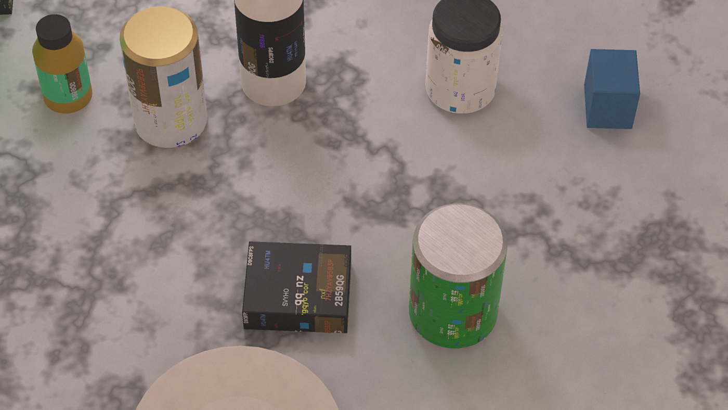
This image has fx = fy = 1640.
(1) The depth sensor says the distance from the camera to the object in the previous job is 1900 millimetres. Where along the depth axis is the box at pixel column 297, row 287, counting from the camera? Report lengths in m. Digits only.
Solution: 1.34
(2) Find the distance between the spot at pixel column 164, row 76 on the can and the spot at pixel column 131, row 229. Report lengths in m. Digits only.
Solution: 0.14
